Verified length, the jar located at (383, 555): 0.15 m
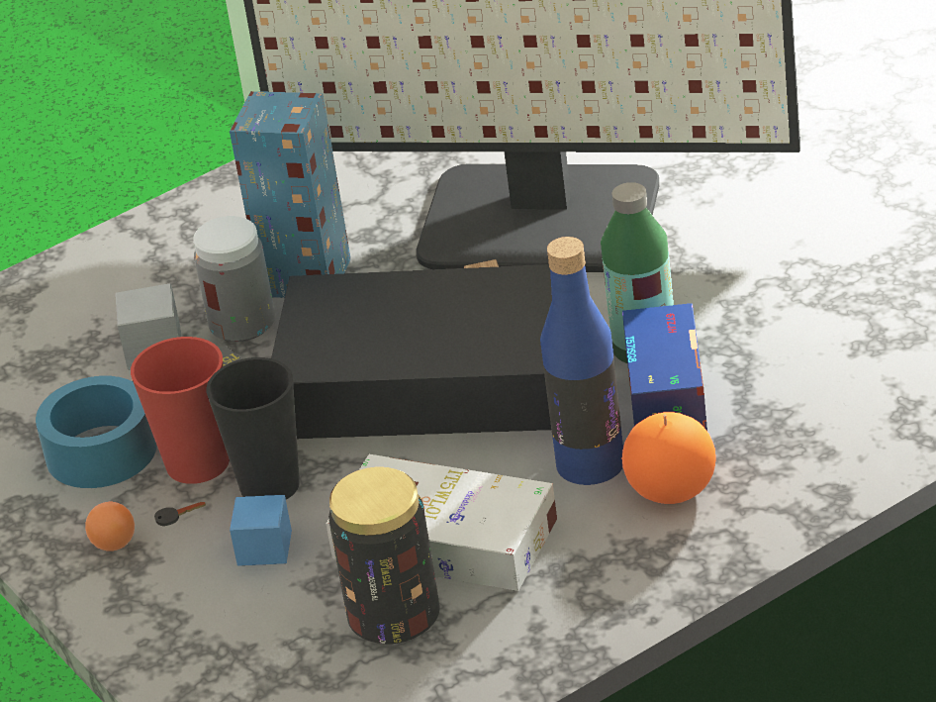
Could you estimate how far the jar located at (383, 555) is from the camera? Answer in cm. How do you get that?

Physical size = 15.0 cm (as stated)
Edges: (368, 469), (399, 642)
Apparent size = √((399 − 368)² + (642 − 469)²) = 176 px
Focal length ≈ 3050 px
Distance from the camera = focal length × physical size / apparent size = 3050 × 15.0 / 176 = 259.9 cm
